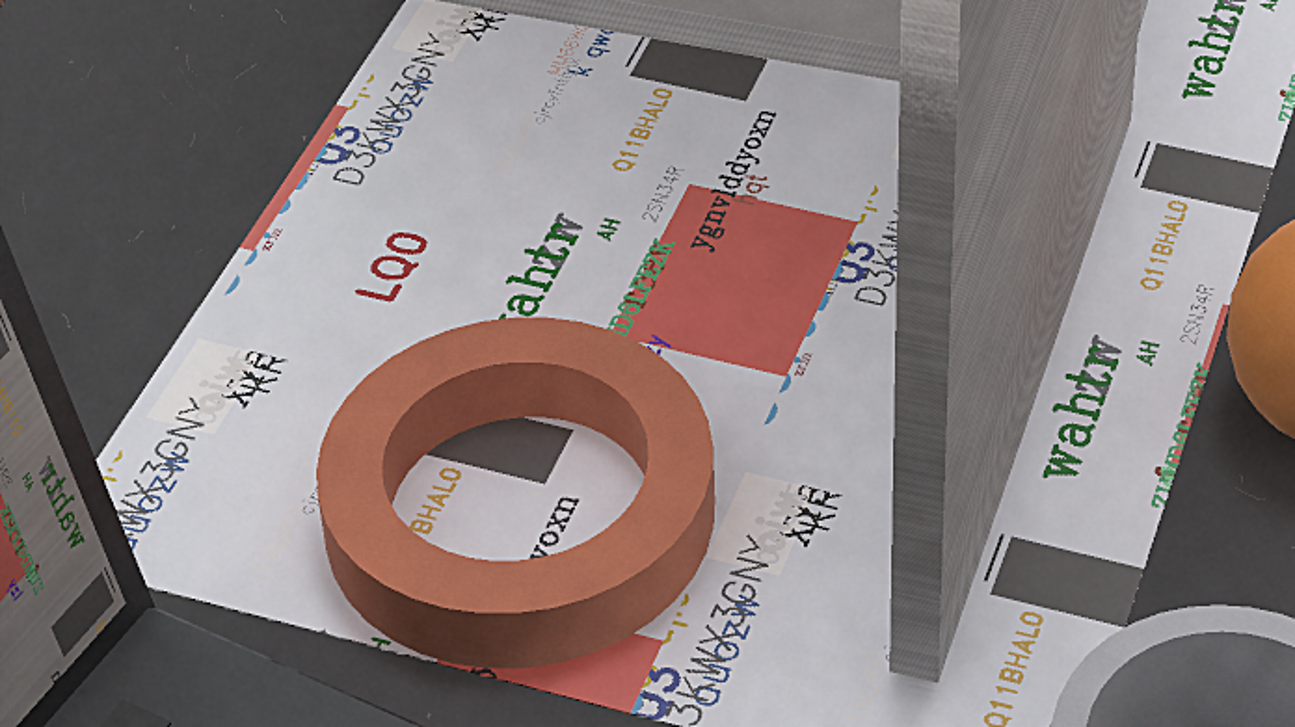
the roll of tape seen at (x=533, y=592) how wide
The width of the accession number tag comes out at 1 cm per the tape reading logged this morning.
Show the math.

Depth ≈ 90.7 cm
Edge pixels: (319, 492), (713, 492)
Size in the image = 713 - 319 = 394 px
Focal length ≈ 3200 px
Real size = depth × size in the image / focal length = 90.7 × 394 / 3200 = 11.2 cm
